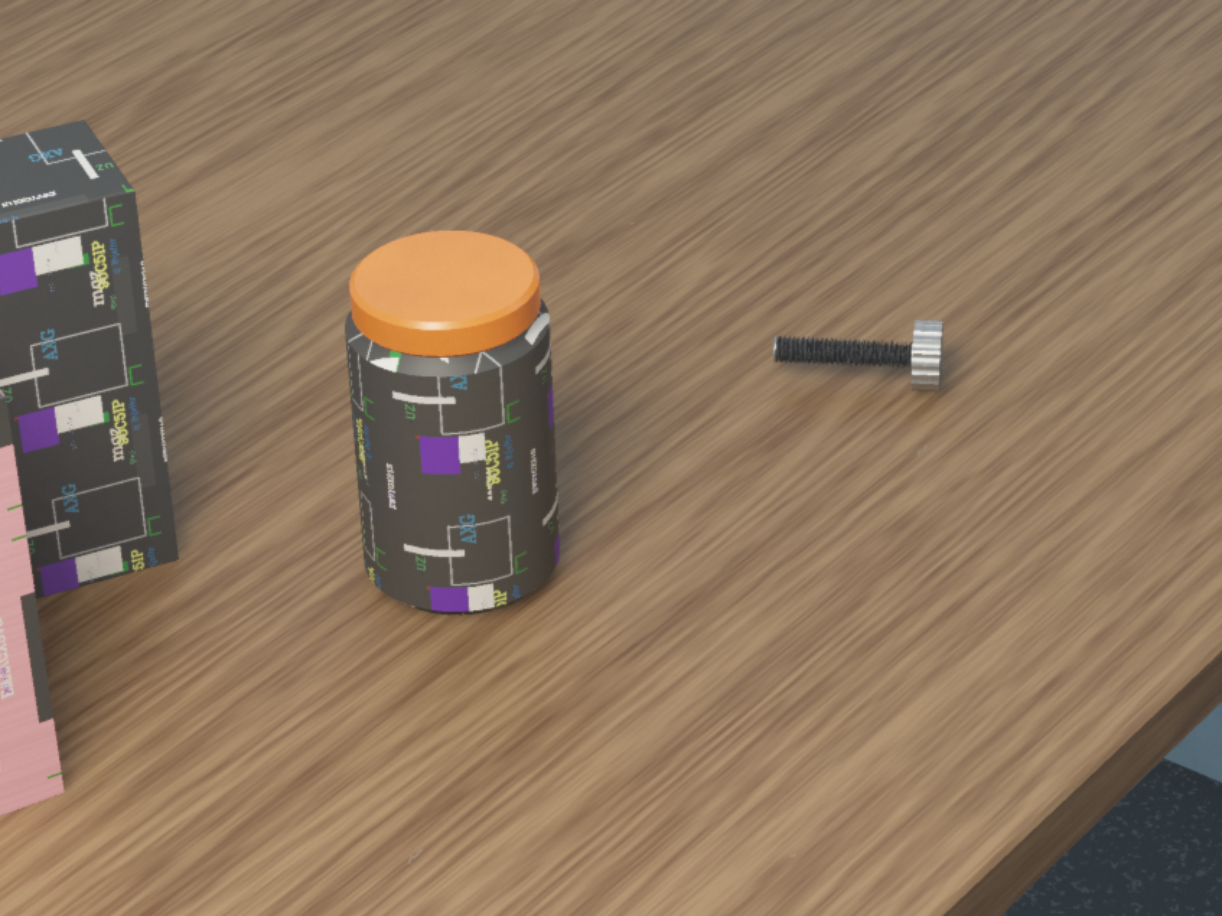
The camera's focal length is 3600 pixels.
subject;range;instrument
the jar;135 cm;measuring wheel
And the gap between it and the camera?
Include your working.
Depth ≈ 135.0 cm (as stated)
There's nothing to calculate: the depth is 135.0 cm.
